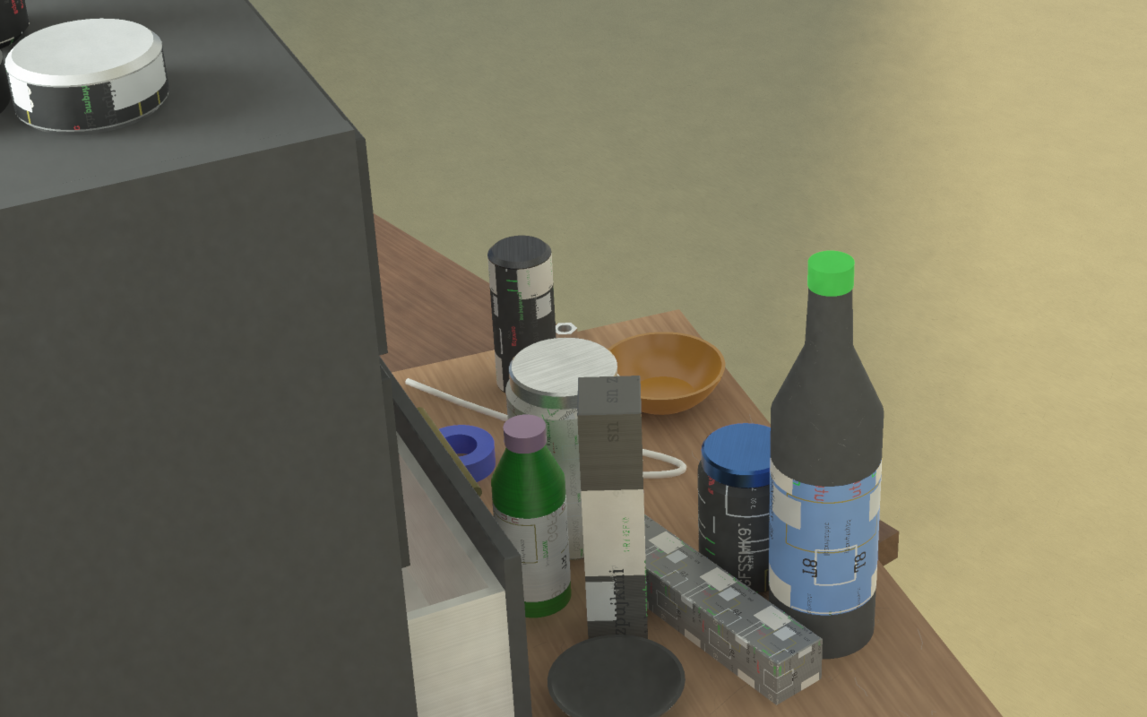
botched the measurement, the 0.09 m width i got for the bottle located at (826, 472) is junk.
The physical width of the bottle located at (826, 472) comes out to 0.07 m.
